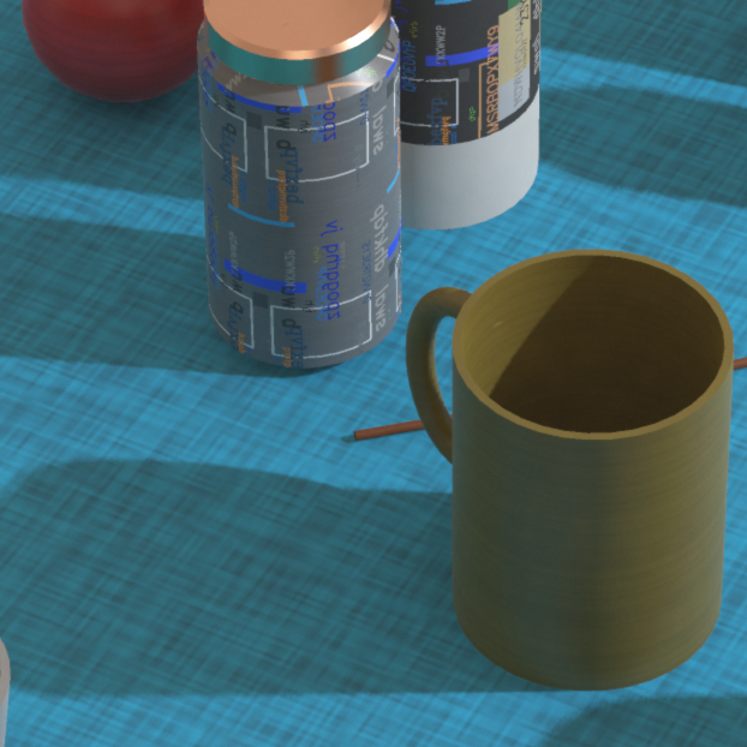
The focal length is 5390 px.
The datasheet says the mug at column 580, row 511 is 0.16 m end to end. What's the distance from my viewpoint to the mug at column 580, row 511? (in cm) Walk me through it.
Physical span: about 16.0 cm (given)
Edge pixels: (549, 254), (635, 684)
Span in the image = sqrt((635 - 549)^2 + (684 - 254)^2) = 439 px
Distance = focal length * physical span / span in the image = 5390 * 16.0 / 439 = 196.4 cm
